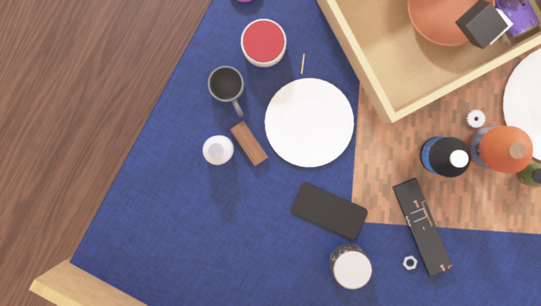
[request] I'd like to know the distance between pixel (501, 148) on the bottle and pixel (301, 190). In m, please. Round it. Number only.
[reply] 0.5
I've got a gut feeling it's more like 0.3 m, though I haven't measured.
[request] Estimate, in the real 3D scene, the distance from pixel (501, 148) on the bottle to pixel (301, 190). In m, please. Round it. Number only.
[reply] 0.5
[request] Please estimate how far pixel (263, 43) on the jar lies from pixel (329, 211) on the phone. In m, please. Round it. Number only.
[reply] 0.4
